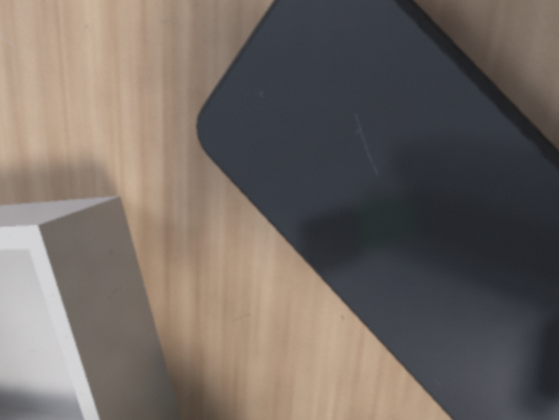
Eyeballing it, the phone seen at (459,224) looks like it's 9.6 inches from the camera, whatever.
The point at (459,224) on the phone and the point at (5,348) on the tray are 8.2 inches apart.
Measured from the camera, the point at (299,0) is 5.8 inches away.
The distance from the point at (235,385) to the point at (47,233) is 3.2 inches.
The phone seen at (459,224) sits 5.6 inches from the camera.
